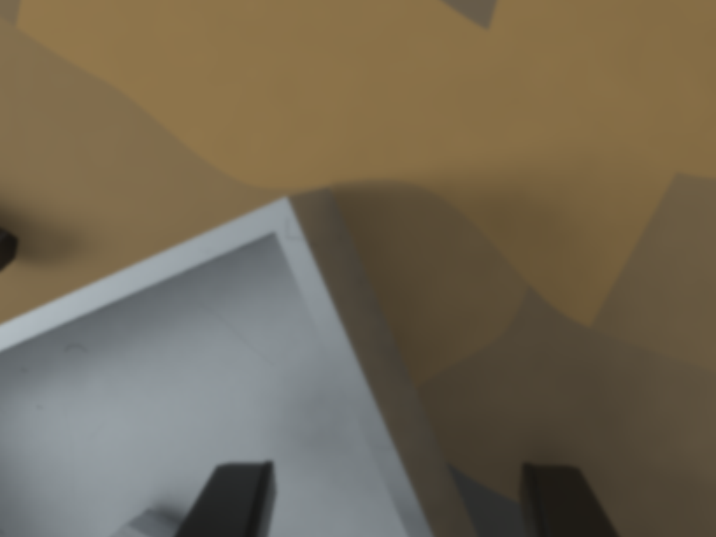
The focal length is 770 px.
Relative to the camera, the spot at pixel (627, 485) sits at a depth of 114 millimeters.
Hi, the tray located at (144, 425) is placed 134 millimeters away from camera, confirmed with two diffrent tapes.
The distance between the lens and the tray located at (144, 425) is 134 millimeters.
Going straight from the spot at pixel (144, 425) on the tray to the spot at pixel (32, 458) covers 25 millimeters.
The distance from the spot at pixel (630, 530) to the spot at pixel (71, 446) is 97 millimeters.
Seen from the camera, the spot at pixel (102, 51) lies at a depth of 127 millimeters.
